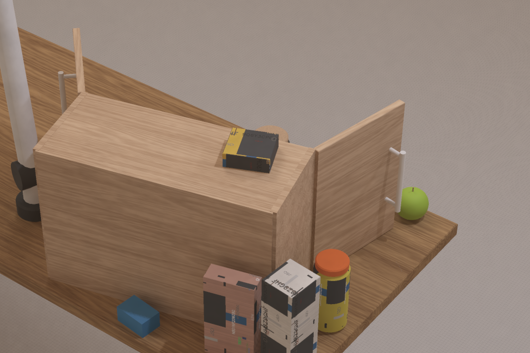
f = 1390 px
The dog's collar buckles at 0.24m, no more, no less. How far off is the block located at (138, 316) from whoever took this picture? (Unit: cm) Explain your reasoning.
Physical span ≈ 7.6 cm
Edges: (120, 303), (155, 328)
Span in pixels = √((155 - 120)² + (328 - 303)²) = 43 px
Distance from the camera = focal length × physical span / span in pixels = 1390 × 7.6 / 43 = 245.7 cm
